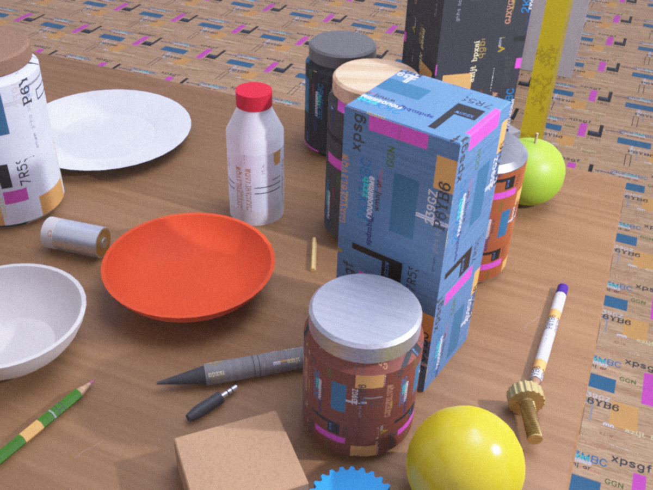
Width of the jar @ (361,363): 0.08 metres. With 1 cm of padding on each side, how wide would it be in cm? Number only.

10

